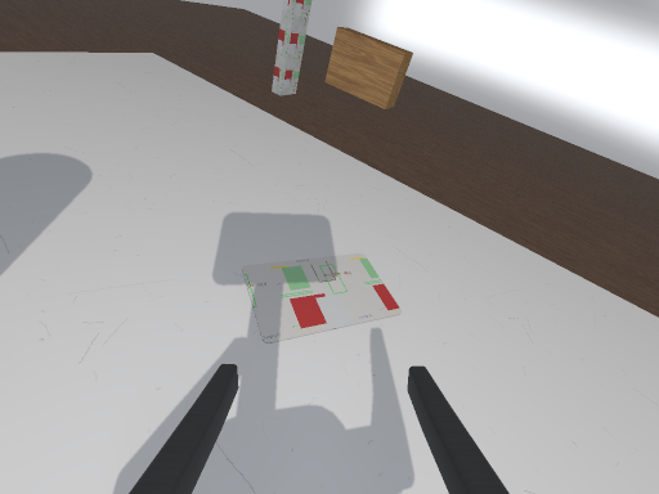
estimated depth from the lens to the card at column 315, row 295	189 mm
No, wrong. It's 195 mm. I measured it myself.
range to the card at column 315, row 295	195 mm
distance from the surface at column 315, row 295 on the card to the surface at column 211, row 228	85 mm
